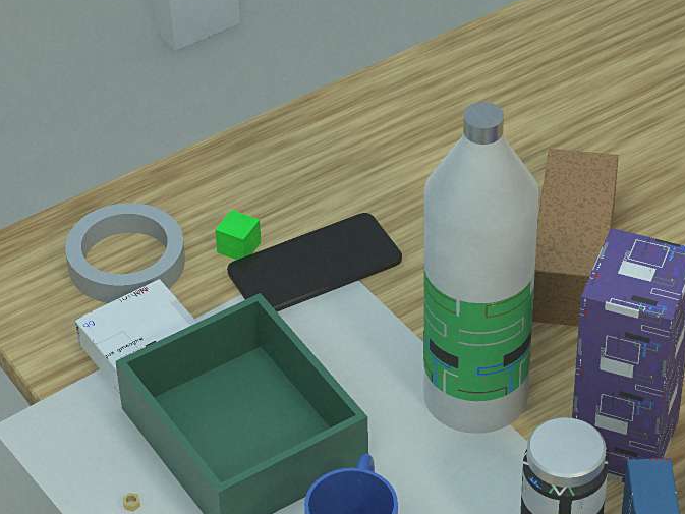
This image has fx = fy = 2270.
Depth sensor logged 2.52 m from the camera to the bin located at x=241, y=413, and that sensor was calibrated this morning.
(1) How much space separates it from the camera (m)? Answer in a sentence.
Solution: I'll go with the given 2.52 m.
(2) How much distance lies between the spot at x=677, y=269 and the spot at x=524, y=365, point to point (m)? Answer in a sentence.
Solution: I get 0.24 m.
